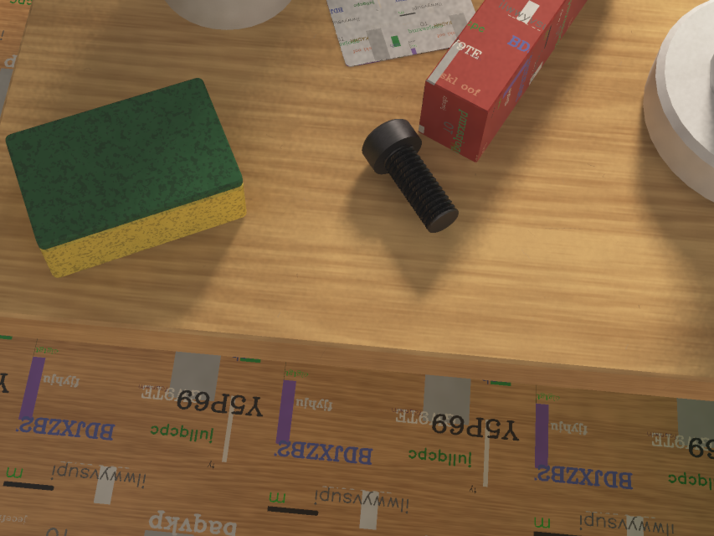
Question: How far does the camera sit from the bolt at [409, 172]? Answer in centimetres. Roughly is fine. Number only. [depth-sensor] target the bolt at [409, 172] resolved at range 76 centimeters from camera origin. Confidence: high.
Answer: 76

